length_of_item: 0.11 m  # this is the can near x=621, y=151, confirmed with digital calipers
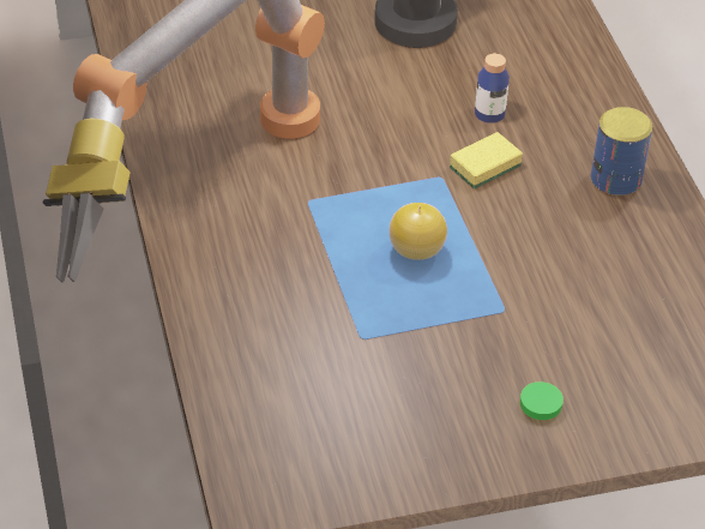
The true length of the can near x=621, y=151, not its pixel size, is 0.11 m.
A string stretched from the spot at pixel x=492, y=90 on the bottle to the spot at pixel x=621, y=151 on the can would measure 0.21 m.
